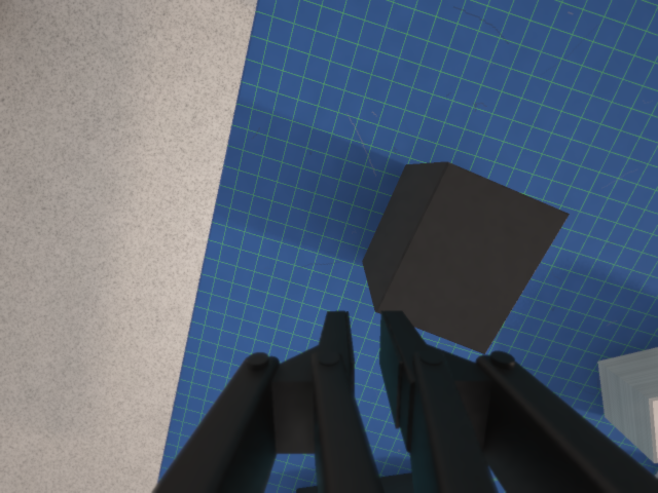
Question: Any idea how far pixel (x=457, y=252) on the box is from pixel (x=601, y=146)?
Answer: about 150 millimetres

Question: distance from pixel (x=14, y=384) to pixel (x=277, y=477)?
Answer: about 1610 millimetres

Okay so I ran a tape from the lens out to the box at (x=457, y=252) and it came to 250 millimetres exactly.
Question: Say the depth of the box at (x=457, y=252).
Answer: 250 millimetres

